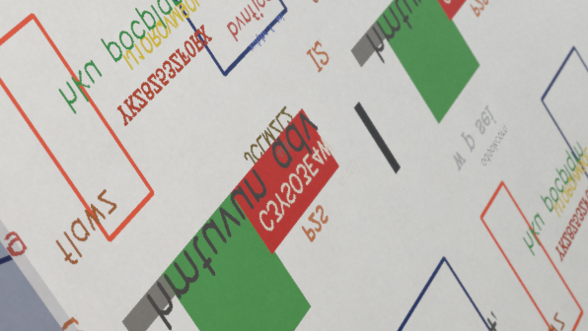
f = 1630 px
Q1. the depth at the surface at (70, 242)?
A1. 153 millimeters.

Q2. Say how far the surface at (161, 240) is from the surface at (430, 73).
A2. 60 millimeters.

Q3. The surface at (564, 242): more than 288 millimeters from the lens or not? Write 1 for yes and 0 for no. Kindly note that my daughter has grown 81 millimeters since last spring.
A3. 0.

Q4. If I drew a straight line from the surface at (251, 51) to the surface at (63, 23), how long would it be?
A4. 28 millimeters.

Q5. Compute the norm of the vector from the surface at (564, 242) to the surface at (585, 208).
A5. 9 millimeters.

